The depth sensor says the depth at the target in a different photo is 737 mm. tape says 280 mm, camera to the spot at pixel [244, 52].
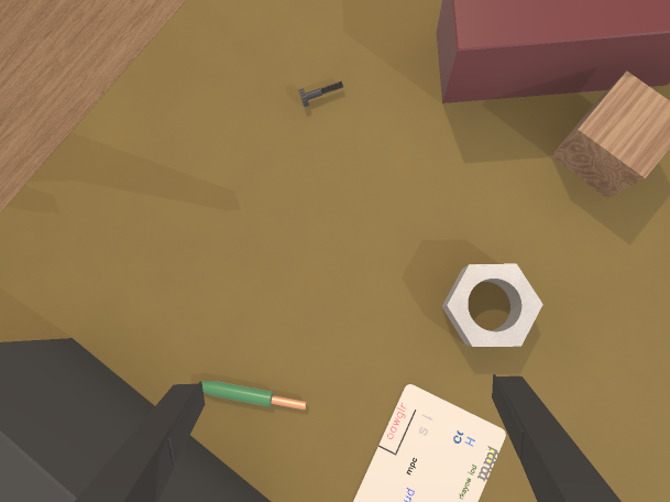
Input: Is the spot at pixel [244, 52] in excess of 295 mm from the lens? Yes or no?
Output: no
